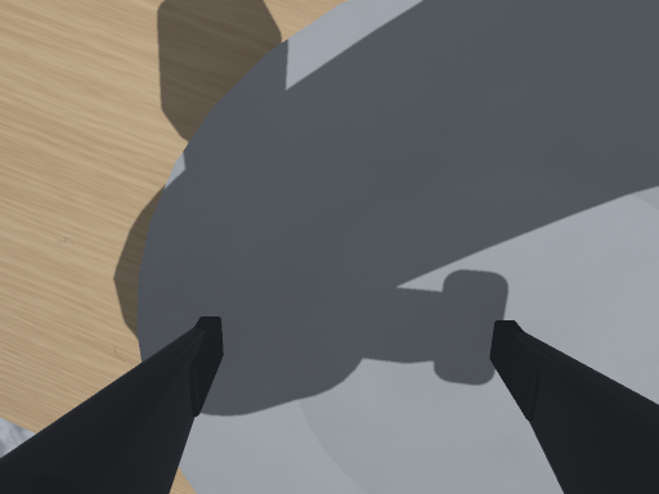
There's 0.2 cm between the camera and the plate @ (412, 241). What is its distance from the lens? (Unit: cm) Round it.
I think there's been a mix-up: it looks like 15 cm, not 0.2 cm.
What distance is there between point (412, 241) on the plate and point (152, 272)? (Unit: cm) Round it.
9 cm.
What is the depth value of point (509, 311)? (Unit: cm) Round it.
15 cm.
